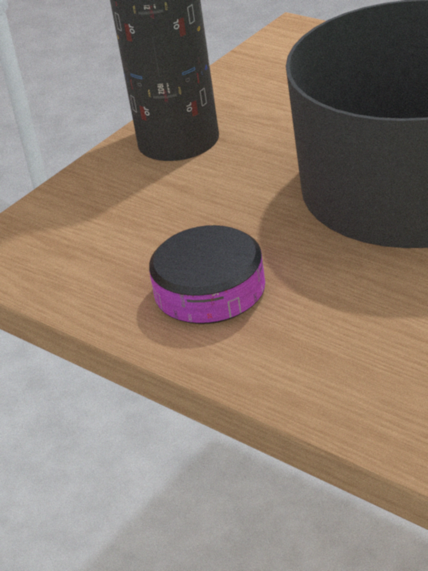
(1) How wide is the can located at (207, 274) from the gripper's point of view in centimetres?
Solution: 8.3
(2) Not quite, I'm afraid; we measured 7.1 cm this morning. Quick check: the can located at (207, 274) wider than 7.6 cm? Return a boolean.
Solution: False
